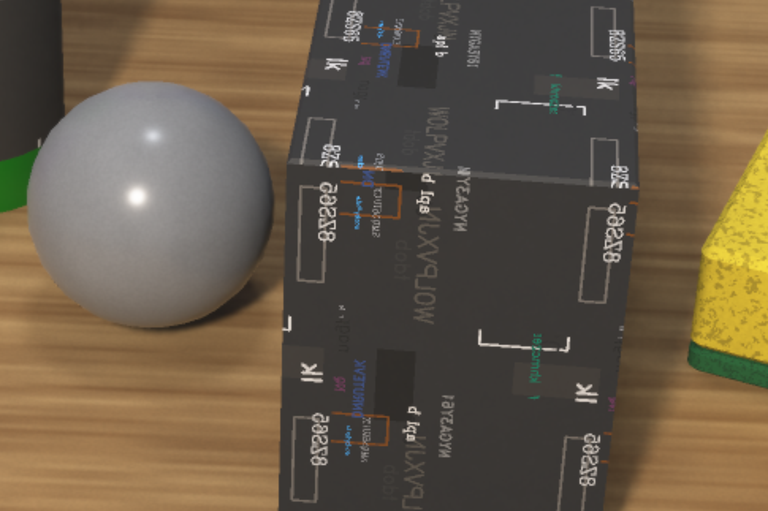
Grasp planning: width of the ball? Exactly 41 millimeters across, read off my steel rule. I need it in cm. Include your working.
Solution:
Real span ≈ 4.1 cm (given)
There's nothing to calculate: the width is 4.1 cm.
